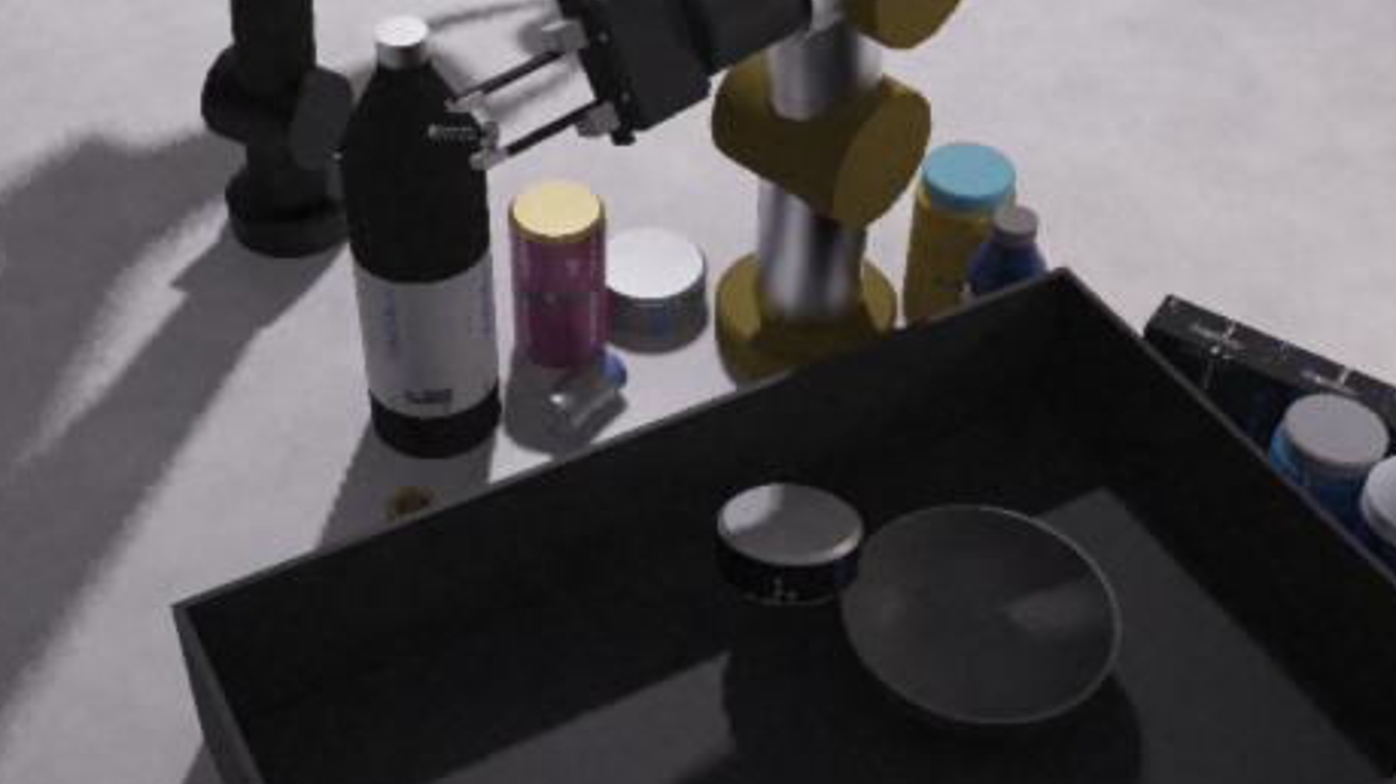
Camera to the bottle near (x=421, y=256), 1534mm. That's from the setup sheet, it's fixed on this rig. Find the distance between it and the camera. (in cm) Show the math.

Distance from the camera = 153.4 cm (as stated)
Answer: 153.4 cm
